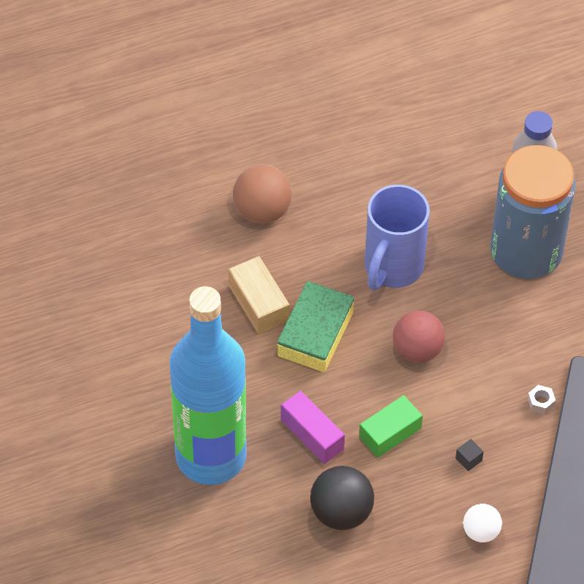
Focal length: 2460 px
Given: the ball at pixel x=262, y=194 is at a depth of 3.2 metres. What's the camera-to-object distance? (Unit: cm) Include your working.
Distance from the camera = 320.0 cm (given)
So the depth is 320.0 cm.
